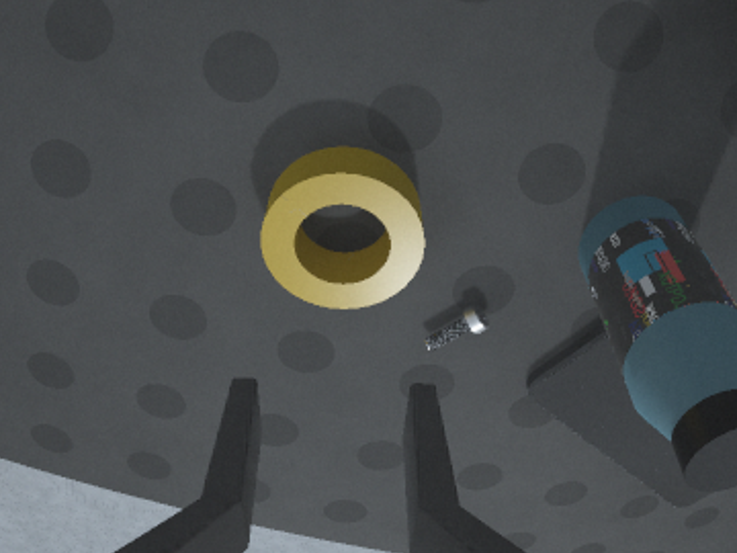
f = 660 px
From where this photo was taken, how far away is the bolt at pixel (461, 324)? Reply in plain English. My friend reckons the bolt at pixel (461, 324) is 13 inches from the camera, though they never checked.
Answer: The bolt at pixel (461, 324) sits about 9.9 inches away.
